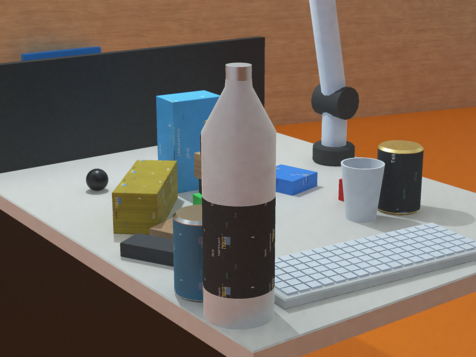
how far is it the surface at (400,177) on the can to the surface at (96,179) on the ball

0.53m

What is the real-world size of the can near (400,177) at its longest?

0.12m

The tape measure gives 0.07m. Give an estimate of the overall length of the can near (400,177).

0.07m

